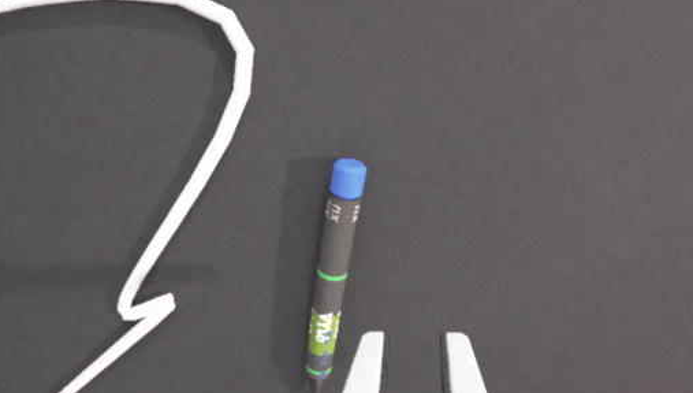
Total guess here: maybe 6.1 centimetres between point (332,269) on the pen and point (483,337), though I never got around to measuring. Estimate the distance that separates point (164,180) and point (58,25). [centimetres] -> Around 5.6 centimetres, point to point.
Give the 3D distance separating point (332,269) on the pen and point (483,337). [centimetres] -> 5.4 centimetres or so.
